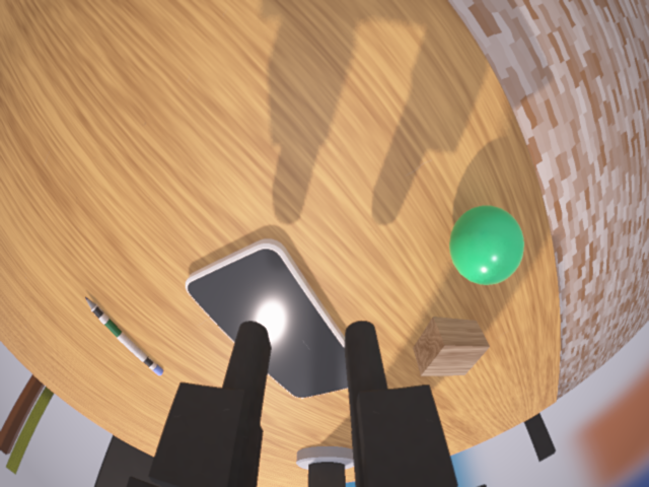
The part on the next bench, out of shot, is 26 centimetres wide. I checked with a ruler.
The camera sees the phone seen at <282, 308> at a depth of 15 centimetres.
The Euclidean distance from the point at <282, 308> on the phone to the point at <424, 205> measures 10 centimetres.
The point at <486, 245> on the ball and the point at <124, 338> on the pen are 27 centimetres apart.
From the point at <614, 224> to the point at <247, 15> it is 217 centimetres.
